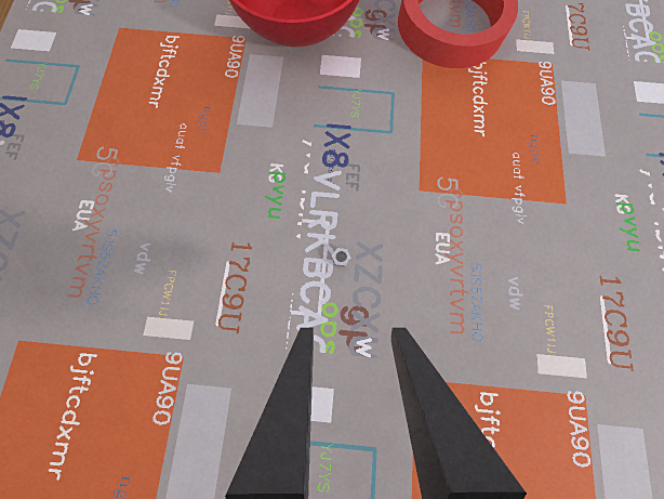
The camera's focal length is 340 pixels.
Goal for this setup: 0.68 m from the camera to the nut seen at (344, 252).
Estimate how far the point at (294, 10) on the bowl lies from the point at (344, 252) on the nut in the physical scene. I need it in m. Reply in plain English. approx 0.241 m
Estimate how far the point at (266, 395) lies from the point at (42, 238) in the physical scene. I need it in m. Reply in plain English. Just about 0.211 m.
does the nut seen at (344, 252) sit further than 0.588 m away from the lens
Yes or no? no
